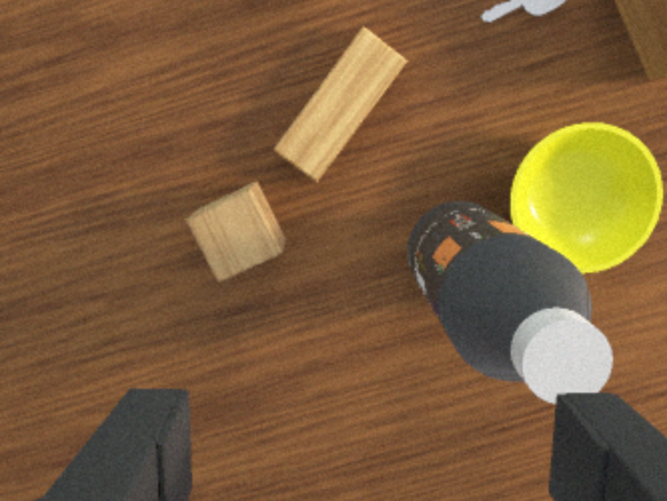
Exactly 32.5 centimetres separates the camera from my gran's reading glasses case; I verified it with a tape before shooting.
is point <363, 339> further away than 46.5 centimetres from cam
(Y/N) N
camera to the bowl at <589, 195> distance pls Maybe 37.6 centimetres.
